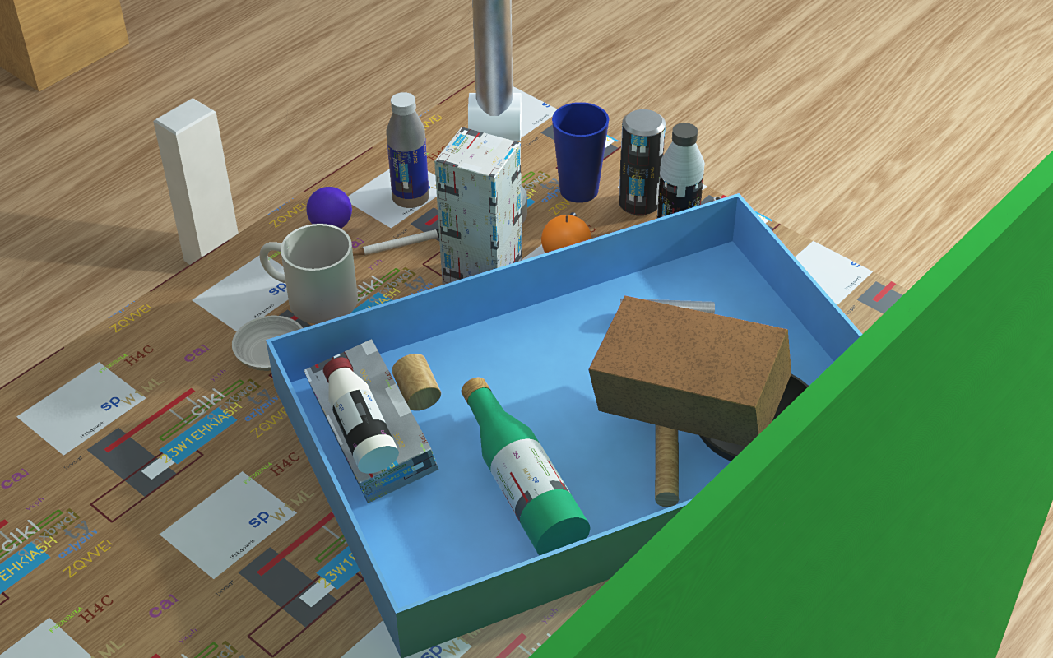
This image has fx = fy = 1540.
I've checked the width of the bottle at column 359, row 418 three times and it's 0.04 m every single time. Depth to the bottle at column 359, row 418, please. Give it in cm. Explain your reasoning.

Actual size = 4.0 cm (your figure)
Edge pixels: (338, 423), (377, 405)
Size in the image = √((377 - 338)² + (423 - 405)²) = 43 px
Depth = focal length × actual size / size in the image = 1540 × 4.0 / 43 = 143.3 cm
